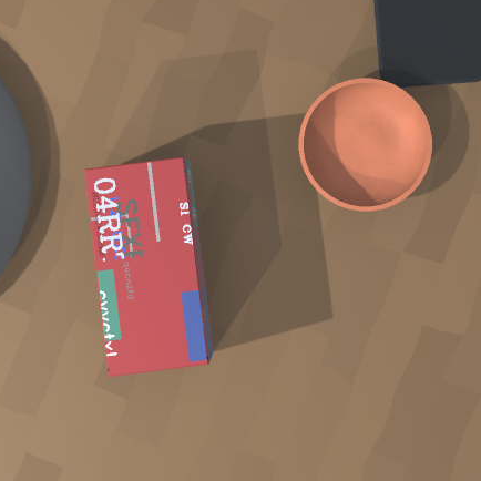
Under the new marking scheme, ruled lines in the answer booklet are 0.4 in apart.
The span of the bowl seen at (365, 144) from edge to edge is 3.3 in.
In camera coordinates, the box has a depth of 29.8 in.
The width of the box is 2.5 in.
